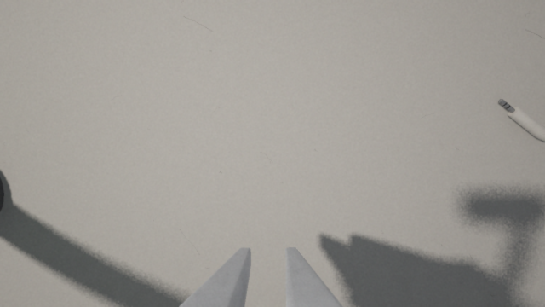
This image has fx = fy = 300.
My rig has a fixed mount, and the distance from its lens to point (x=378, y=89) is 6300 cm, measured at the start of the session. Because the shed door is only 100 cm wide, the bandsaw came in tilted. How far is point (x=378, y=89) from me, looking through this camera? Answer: 6300 cm can't be right. It looks like about 24.4 cm.
